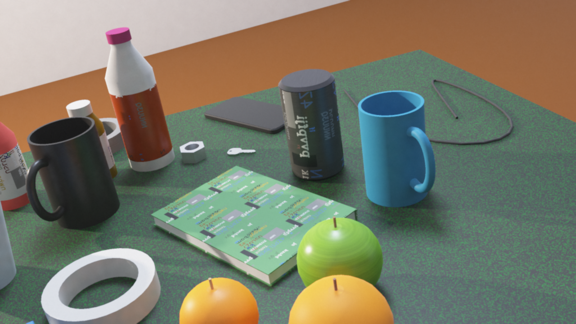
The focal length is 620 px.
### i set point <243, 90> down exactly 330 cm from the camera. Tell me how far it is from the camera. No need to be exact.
330 cm

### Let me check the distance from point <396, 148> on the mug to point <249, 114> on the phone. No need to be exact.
Roughly 35 cm

